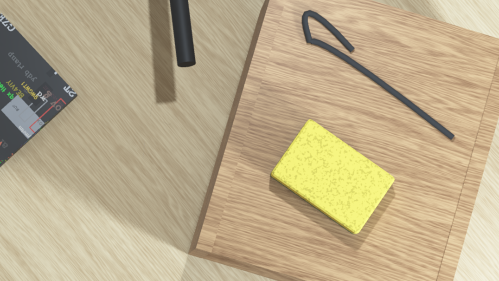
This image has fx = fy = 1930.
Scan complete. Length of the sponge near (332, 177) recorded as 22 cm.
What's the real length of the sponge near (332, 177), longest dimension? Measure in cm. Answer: 22 cm
